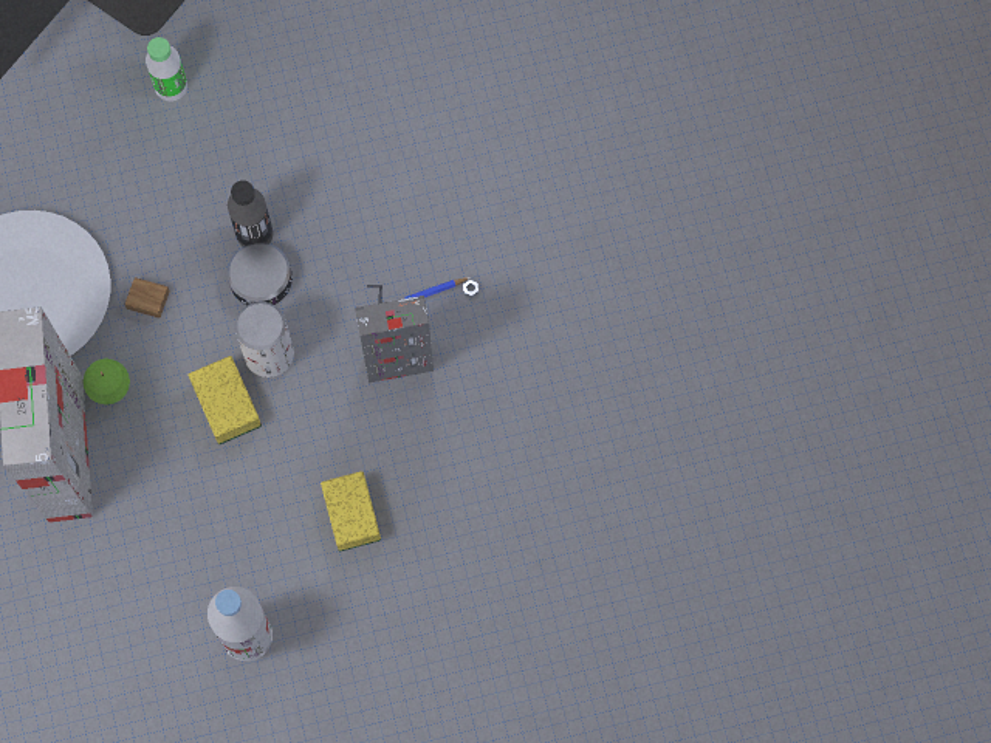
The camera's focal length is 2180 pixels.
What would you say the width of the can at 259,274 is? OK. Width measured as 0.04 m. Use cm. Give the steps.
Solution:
Actual span ≈ 4.0 cm (your figure)
There's nothing to calculate: the width is 4.0 cm.
